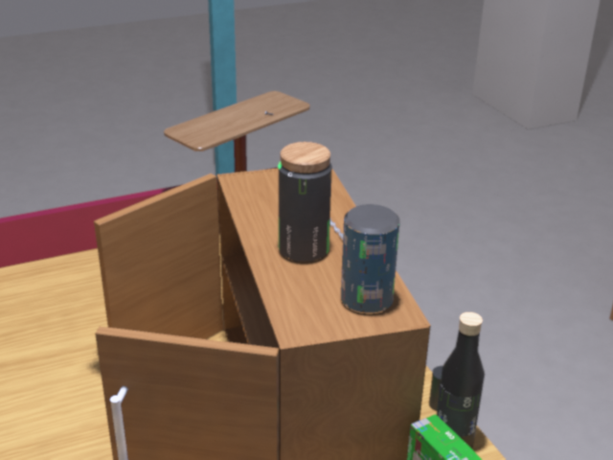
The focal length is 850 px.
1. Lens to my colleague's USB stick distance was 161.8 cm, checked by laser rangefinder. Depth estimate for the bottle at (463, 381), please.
The camera sees the bottle at (463, 381) at a depth of 118.8 cm.
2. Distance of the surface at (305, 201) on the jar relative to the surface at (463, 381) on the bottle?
Measured point to point, the surface at (463, 381) on the bottle and the surface at (305, 201) on the jar are 34.9 cm apart.
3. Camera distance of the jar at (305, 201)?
The jar at (305, 201) is at a depth of 108 cm.
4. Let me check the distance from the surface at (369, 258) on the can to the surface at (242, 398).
As the crow flies, the surface at (369, 258) on the can to the surface at (242, 398) is 22.6 cm.
